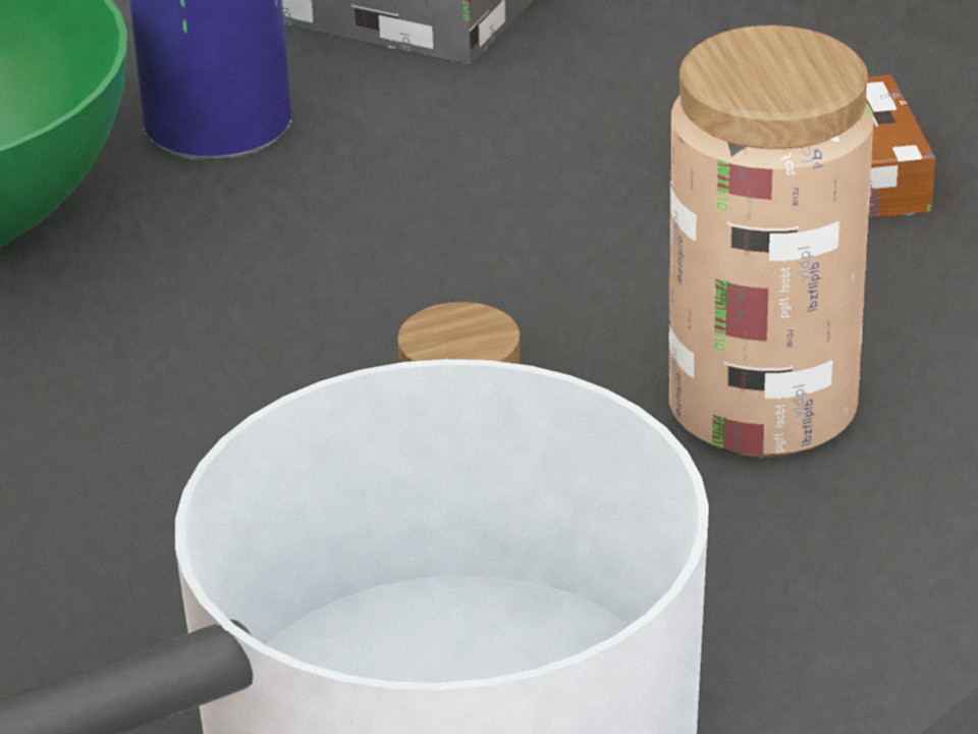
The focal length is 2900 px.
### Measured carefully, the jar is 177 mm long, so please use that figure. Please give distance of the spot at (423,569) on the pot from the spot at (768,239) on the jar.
187 mm

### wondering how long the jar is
177 mm

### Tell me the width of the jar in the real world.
79 mm

